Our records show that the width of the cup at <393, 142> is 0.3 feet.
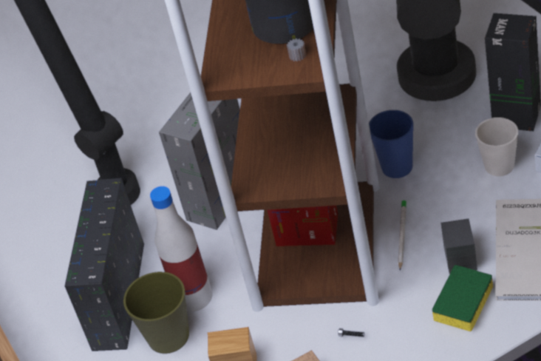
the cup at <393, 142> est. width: 0.3 feet
